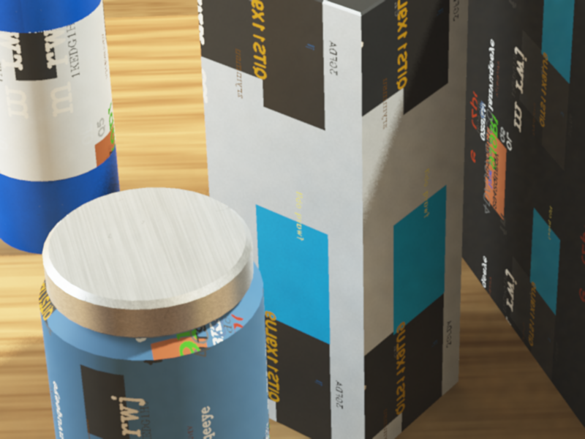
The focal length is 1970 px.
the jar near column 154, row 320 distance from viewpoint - 62.4 centimeters.
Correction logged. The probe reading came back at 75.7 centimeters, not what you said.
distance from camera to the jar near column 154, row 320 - 75.7 centimeters.
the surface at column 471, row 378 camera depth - 99.3 centimeters.
